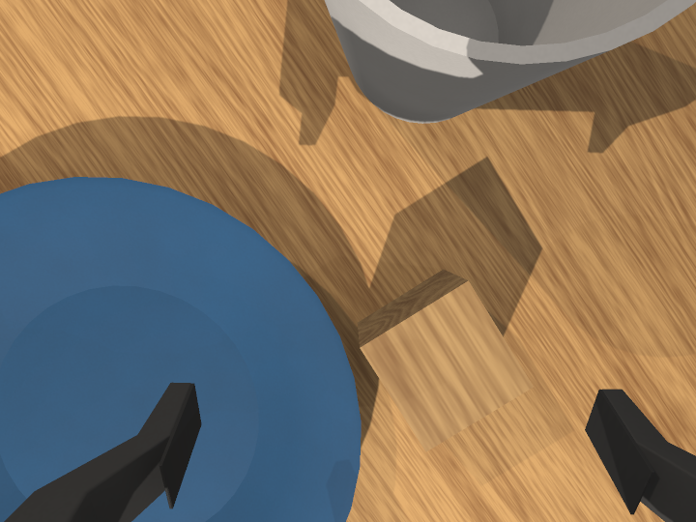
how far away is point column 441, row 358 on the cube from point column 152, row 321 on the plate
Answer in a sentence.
In the real scene, point column 152, row 321 on the plate and point column 441, row 358 on the cube are separated by 114 mm, point to point.

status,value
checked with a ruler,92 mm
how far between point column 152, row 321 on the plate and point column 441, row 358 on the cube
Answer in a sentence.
Measured point to point, point column 152, row 321 on the plate and point column 441, row 358 on the cube are 92 mm apart.

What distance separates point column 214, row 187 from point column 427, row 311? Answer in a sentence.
The Euclidean distance from point column 214, row 187 to point column 427, row 311 measures 79 mm.

